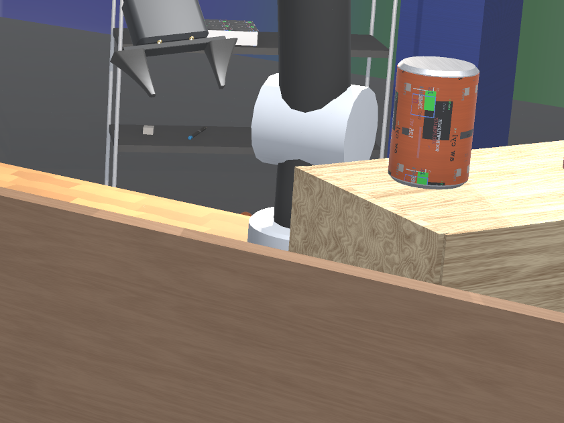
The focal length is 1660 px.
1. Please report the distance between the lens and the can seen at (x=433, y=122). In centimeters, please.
149cm
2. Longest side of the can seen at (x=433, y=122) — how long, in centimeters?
12cm
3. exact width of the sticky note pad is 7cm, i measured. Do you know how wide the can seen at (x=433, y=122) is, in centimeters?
7cm
